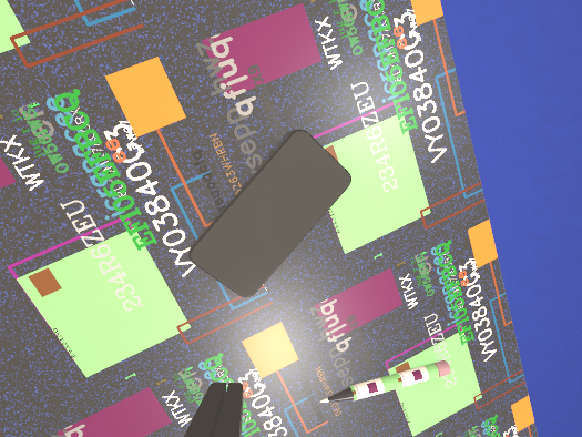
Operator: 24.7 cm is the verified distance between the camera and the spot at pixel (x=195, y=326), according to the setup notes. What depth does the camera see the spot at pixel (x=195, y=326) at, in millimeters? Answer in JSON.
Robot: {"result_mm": 247}
